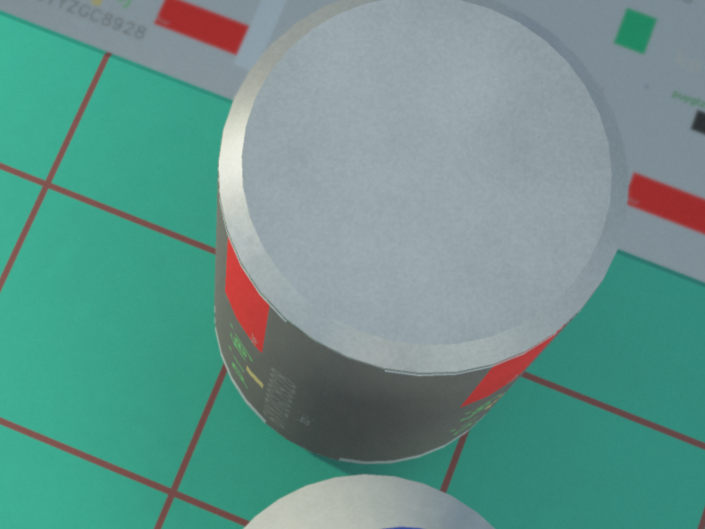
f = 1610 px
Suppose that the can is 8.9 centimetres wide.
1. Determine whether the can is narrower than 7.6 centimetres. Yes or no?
no
